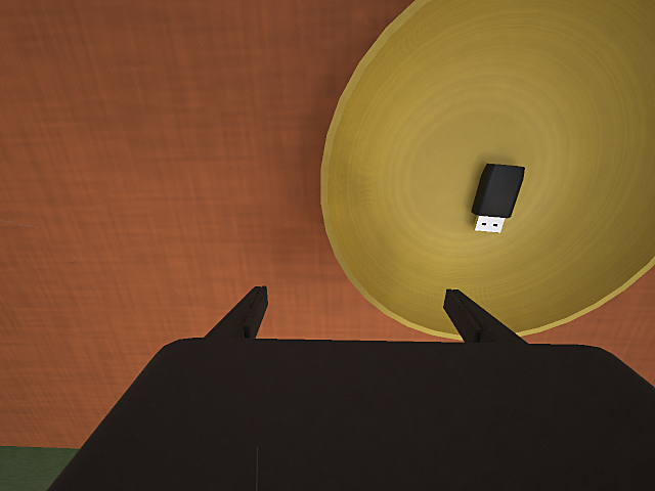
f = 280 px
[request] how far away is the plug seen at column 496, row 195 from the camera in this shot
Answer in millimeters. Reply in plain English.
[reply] It's roughly 147mm from the lens.
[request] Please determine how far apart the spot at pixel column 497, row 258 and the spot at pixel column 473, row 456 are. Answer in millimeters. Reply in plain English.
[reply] Straight line: 156mm.
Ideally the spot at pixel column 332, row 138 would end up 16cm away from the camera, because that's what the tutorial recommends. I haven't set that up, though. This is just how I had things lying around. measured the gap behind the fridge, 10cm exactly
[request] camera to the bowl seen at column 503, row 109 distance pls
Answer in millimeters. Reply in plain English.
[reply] Roughly 139mm.
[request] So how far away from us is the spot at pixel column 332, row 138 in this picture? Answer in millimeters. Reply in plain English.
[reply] Its depth is about 114mm.
